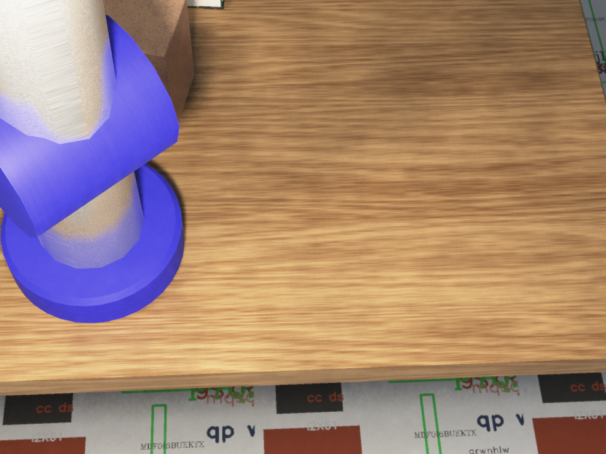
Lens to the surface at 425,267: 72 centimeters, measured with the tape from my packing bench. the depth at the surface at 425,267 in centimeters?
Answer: Depth: 72 centimeters.
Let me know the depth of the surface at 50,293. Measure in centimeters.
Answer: The depth is 66 centimeters.
